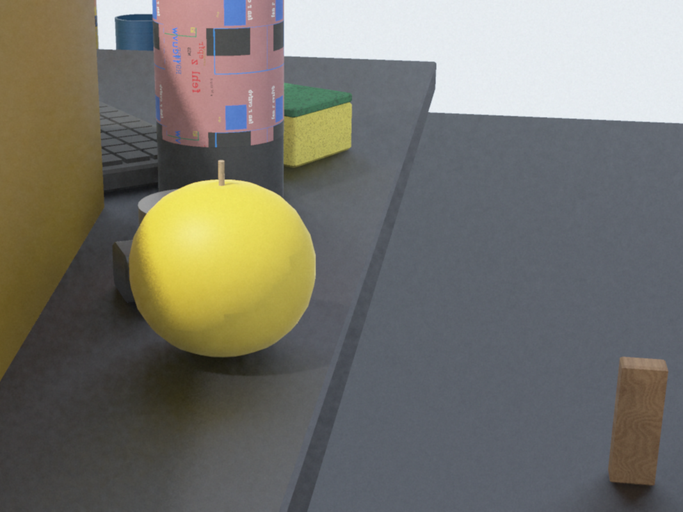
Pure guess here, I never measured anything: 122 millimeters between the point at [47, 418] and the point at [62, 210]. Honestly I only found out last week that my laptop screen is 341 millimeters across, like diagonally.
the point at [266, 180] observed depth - 691 millimeters
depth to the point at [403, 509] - 2007 millimeters
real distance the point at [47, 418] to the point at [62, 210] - 166 millimeters
